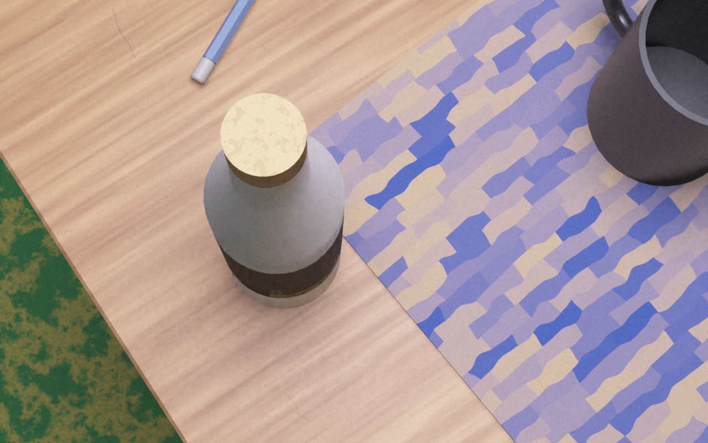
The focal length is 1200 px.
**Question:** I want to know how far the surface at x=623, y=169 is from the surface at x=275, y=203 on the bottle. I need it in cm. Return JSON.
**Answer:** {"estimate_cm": 26.2}

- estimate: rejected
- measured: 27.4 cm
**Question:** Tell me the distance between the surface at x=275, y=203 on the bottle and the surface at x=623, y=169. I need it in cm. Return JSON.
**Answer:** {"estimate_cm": 27.4}

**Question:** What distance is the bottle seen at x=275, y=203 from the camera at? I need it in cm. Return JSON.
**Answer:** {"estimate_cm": 47.7}

